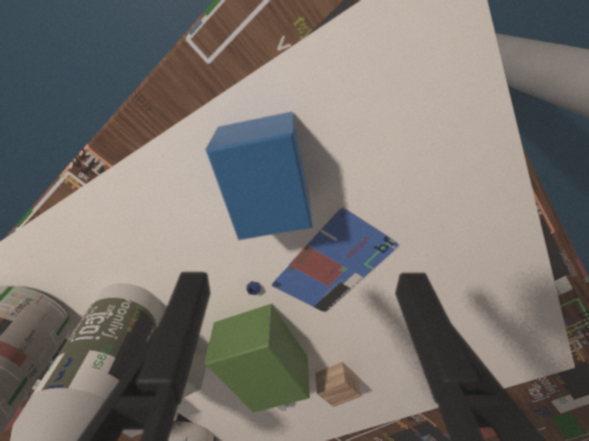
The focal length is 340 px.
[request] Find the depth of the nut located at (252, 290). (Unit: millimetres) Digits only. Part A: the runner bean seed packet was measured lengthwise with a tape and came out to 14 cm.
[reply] 262
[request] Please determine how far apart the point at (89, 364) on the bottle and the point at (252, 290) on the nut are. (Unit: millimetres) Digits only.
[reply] 112
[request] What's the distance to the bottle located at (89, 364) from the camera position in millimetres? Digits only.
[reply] 203
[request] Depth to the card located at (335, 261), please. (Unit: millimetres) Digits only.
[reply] 249
